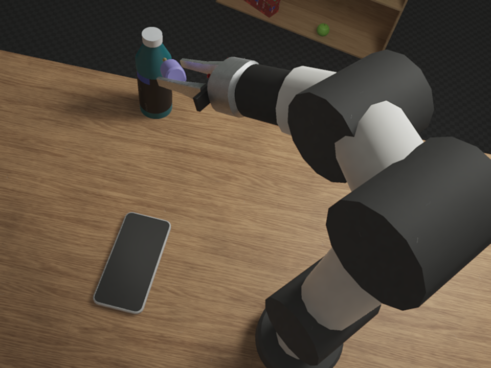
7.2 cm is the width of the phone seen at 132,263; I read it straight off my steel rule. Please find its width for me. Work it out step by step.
Actual size ≈ 7.2 cm (your figure)
There's nothing to calculate: the width is 7.2 cm.
